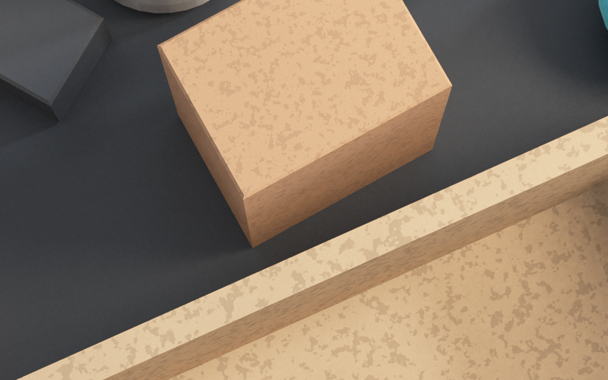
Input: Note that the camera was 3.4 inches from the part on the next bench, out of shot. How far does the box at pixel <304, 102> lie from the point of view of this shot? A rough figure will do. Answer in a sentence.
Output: The range from the camera to the box at pixel <304, 102> is 21 inches.
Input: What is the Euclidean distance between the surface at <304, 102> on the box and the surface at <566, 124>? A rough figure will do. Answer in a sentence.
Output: A straight line from the surface at <304, 102> on the box to the surface at <566, 124> would be 5 inches long.
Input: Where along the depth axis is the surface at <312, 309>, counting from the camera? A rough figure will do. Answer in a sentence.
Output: The depth of the surface at <312, 309> is 24 inches.
